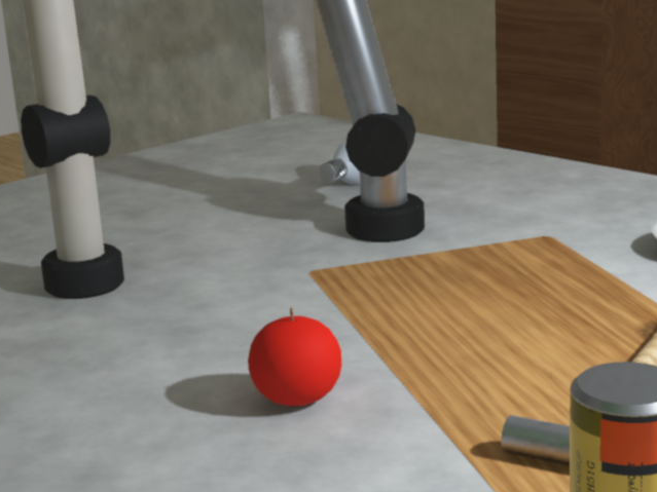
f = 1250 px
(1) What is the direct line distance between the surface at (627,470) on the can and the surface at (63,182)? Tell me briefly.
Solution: Around 708 millimeters.
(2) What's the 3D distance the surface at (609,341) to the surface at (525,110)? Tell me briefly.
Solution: It comes to 1788 millimeters.
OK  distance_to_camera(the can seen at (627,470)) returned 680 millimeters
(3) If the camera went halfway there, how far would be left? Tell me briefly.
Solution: That would be 340 millimeters.
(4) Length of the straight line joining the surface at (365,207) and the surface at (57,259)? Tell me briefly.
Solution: Straight line: 332 millimeters.
